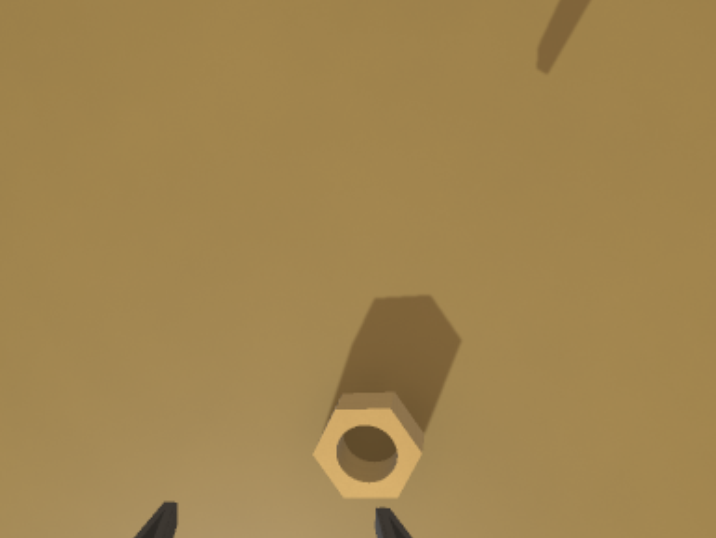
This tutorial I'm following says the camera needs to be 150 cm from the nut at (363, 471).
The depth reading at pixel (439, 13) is 20.5 cm.
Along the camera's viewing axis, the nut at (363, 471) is 22.2 cm out.
